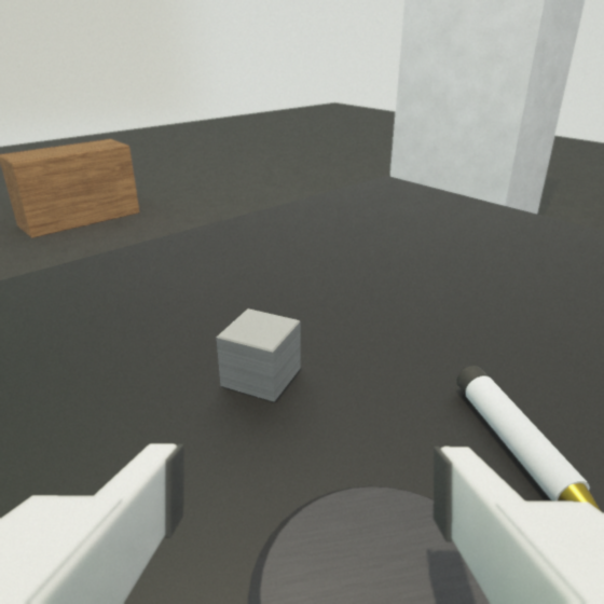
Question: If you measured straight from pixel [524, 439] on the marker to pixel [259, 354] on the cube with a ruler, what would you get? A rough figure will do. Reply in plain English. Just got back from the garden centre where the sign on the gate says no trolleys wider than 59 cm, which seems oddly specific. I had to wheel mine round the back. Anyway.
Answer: Just about 13 cm.

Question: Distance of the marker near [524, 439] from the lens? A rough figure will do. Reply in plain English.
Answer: Around 24 cm.

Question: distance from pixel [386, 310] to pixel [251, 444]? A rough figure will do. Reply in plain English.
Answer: I get 16 cm.

